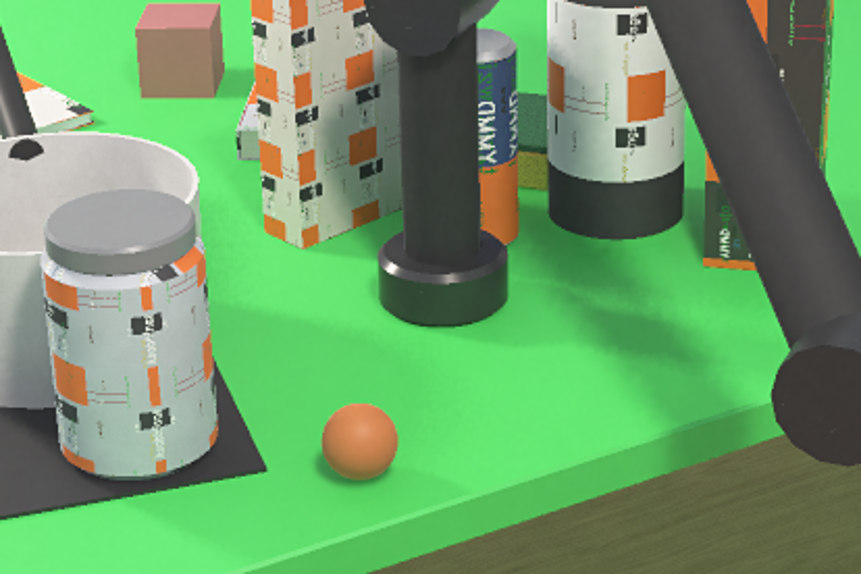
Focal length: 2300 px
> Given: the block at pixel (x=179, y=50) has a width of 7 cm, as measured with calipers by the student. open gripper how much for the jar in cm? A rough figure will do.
9 cm
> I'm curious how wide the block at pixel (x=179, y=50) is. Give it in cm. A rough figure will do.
The stated value is 7 cm.
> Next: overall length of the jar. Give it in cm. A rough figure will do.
17 cm end to end.
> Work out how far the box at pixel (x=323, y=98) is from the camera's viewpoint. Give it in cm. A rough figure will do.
166 cm.
